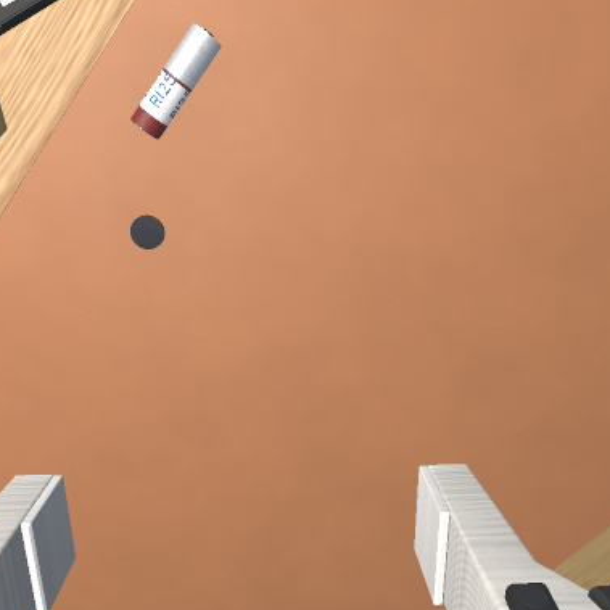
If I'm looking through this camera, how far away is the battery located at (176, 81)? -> 320 millimeters
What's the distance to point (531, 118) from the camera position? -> 357 millimeters
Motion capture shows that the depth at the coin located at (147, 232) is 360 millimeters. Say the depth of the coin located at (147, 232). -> 360 millimeters
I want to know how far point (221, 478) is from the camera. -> 420 millimeters
